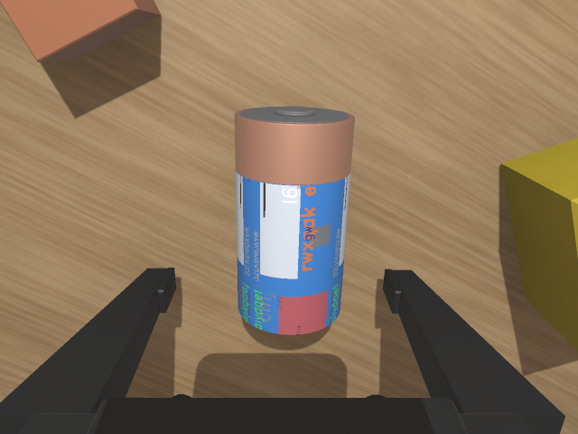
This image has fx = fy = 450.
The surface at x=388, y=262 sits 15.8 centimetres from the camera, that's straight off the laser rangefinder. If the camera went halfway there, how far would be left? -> 7.9 centimetres
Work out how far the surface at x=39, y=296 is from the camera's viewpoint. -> 15.9 centimetres
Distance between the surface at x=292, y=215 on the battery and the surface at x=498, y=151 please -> 7.6 centimetres
